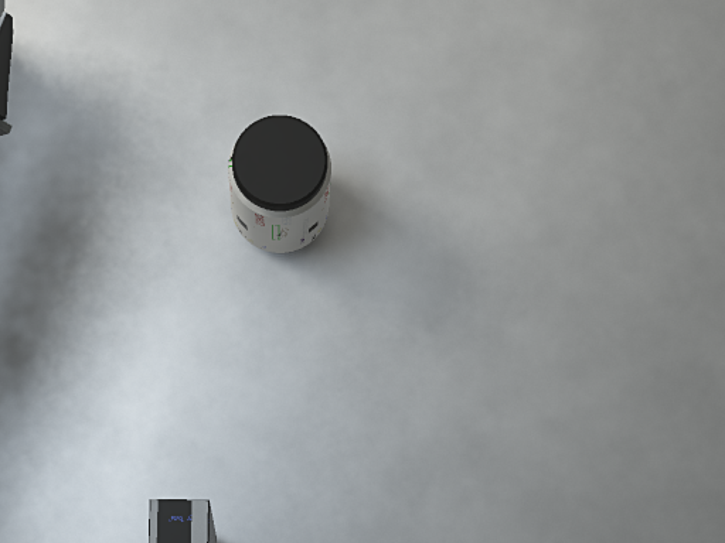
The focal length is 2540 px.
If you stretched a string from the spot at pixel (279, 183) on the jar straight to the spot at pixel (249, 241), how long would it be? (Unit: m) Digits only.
0.12
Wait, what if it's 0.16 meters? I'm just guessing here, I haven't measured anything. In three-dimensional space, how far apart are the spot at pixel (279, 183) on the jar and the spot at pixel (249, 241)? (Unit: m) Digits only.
0.12
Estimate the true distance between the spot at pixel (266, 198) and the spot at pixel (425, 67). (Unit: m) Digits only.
0.22
